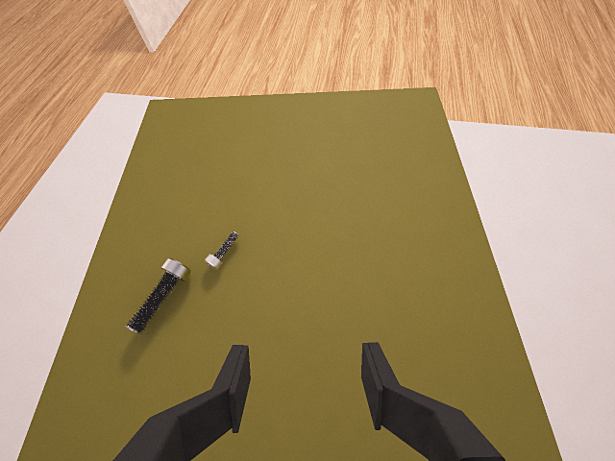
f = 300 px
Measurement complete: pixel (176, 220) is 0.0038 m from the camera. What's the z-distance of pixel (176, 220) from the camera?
About 0.314 m, going by the photo. Is 0.0038 m a typo?
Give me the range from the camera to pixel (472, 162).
Roughly 0.335 m
